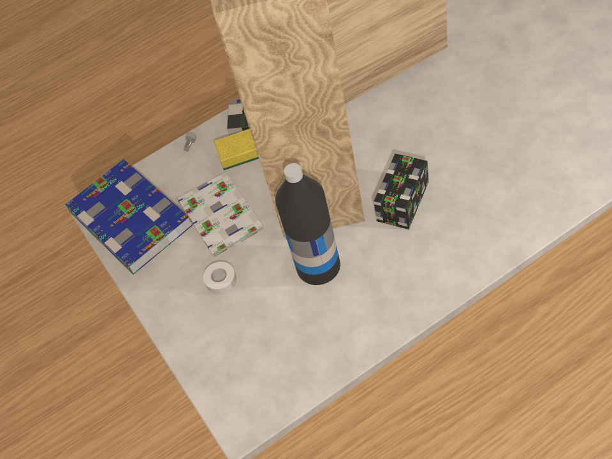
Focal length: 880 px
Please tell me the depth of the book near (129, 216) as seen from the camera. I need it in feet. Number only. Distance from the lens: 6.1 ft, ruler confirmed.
6.1

